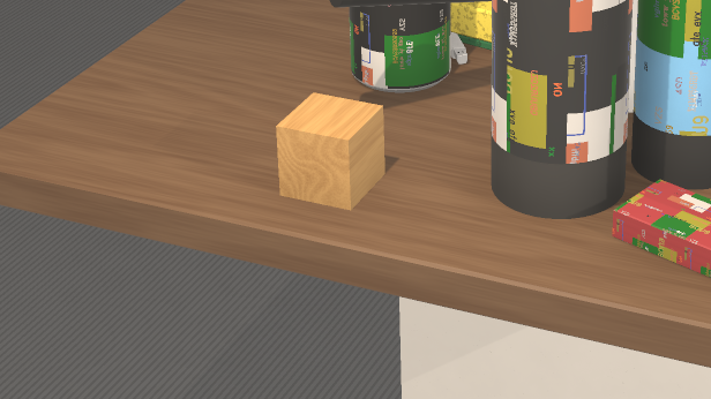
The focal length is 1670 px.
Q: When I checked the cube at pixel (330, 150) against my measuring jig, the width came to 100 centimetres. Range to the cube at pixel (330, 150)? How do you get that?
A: 100 centimetres can't be right, so I'll go by the picture.
True size ~ 7.3 cm
Edges: (277, 140), (383, 161)
Size in pixels = sqrt((383 - 277)**2 + (161 - 140)**2) = 108 px
Distance from the camera = focal length * true size / size in pixels = 1670 * 7.3 / 108 = 112.9 cm
